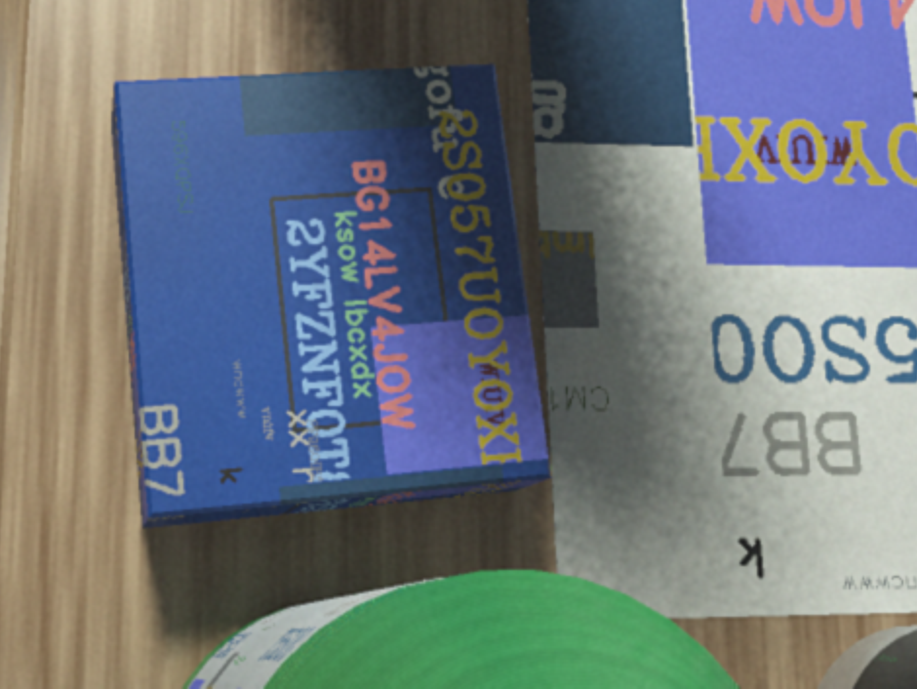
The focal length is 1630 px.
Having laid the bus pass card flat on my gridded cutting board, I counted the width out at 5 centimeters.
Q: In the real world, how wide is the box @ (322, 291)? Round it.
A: Roughly 7 centimeters.
